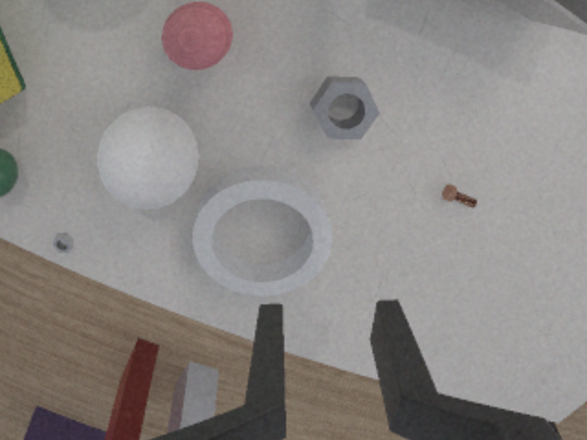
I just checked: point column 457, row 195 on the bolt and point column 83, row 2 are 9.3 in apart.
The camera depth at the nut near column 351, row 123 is 8.1 in.
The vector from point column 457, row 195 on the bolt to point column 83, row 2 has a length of 9.3 in.
